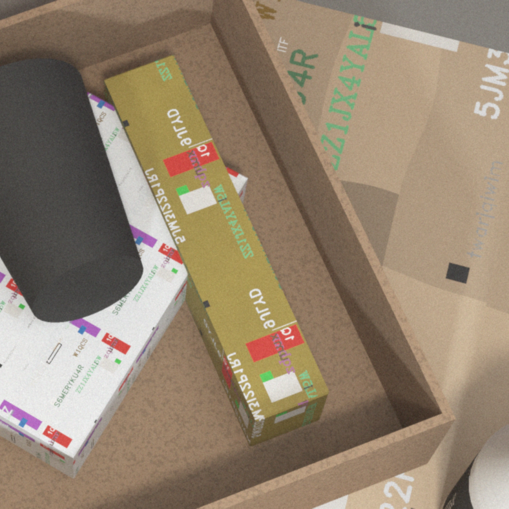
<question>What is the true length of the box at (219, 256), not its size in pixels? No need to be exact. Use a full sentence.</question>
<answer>The overall length of the box at (219, 256) works out to 0.19 meters.</answer>
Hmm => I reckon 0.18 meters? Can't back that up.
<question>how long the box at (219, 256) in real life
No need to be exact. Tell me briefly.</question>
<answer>Along its longest axis, the box at (219, 256) measures 0.19 meters.</answer>
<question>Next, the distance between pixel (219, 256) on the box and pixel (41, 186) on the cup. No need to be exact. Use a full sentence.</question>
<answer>As the crow flies, pixel (219, 256) on the box to pixel (41, 186) on the cup is 0.1 meters.</answer>
